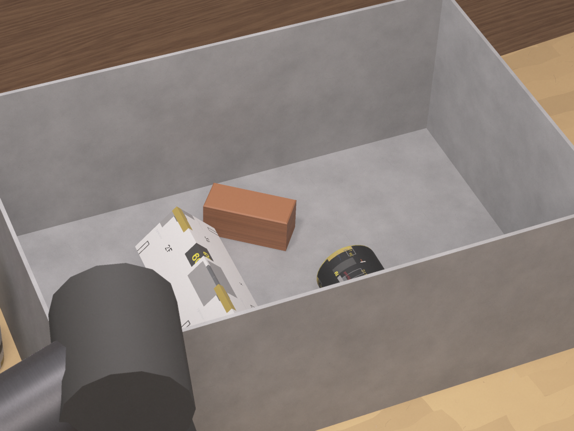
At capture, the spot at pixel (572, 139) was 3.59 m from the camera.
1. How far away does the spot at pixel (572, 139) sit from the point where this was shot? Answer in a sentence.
The camera is separated from the spot at pixel (572, 139) by 3.59 m.
